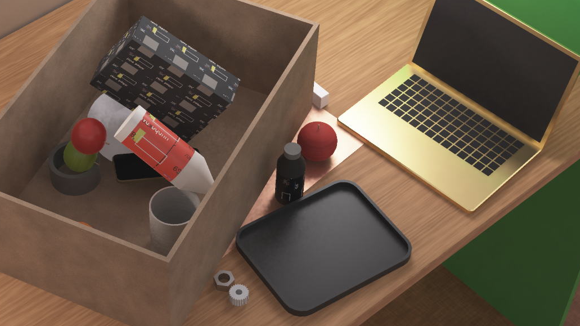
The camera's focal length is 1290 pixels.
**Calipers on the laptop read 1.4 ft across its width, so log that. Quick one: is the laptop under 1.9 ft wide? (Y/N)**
Y

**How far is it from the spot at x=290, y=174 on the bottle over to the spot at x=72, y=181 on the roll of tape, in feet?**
1.7

